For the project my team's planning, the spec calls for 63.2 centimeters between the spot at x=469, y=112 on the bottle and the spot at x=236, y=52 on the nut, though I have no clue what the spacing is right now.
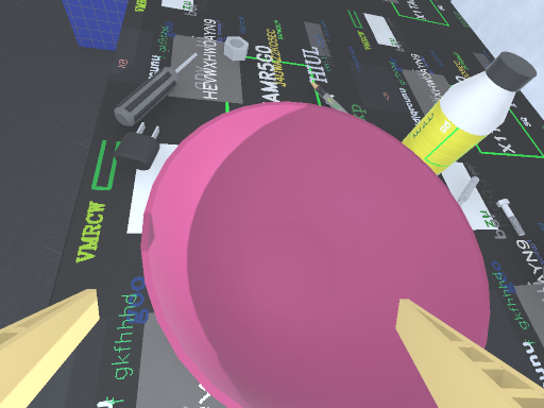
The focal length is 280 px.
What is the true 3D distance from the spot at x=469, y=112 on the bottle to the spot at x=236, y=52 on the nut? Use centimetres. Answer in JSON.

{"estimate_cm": 24.5}

